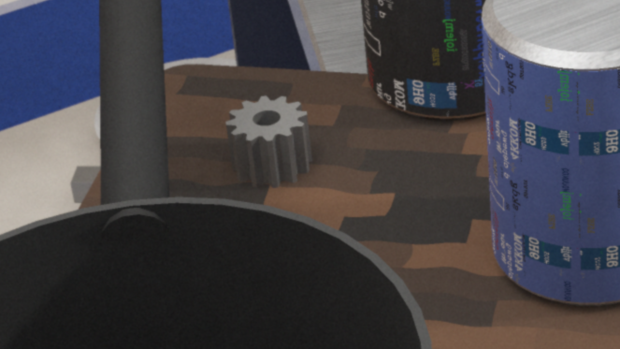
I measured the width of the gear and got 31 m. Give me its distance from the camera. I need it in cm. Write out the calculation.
31 m can't be right, so I'll go by the picture.
True size ~ 3.1 cm
Edge pixels: (229, 146), (308, 137)
Apparent size = sqrt((308 - 229)**2 + (146 - 137)**2) = 80 px
Focal length ~ 1900 px
Depth = focal length * true size / apparent size = 1900 * 3.1 / 80 = 73.6 cm
